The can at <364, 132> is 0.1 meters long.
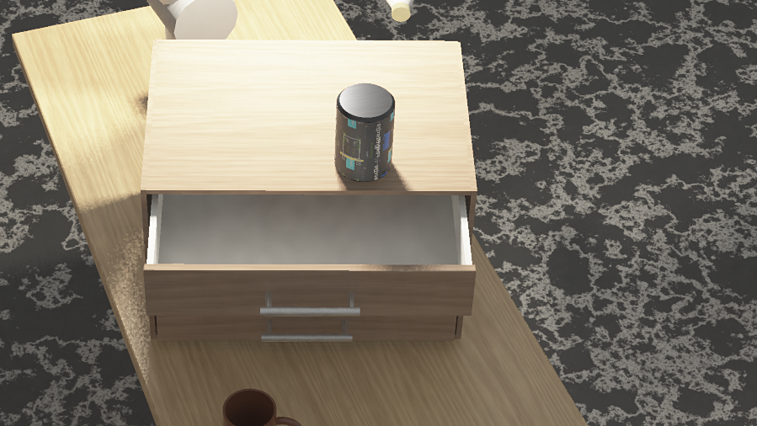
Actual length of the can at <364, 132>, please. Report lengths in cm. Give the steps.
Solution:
True span ≈ 10.0 cm (your figure)
So the length is 10.0 cm.
